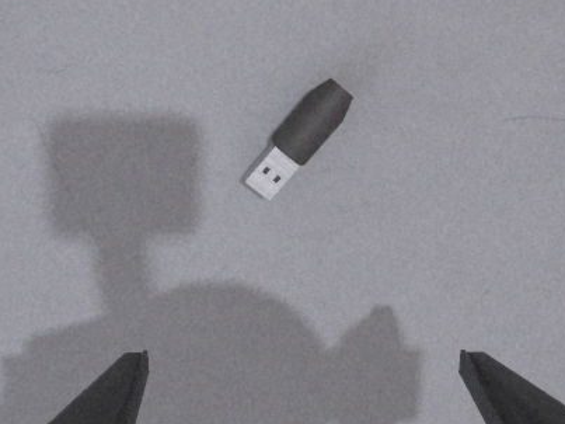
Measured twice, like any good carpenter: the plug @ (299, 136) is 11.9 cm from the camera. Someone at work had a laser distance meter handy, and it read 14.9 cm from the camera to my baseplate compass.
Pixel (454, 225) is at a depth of 13.8 cm.
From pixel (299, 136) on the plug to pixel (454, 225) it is 3.9 cm.
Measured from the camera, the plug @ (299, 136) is 11.9 cm away.
